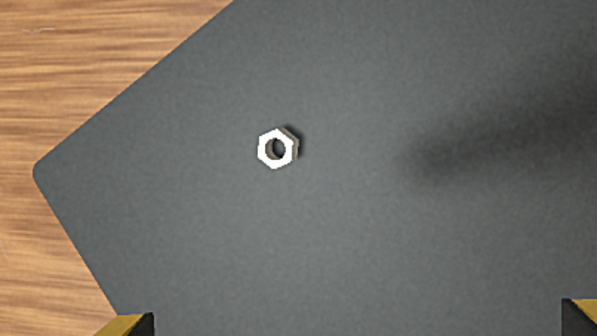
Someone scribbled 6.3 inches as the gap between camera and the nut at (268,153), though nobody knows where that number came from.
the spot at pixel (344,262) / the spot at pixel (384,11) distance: 4.6 inches.
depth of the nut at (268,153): 11.6 inches.
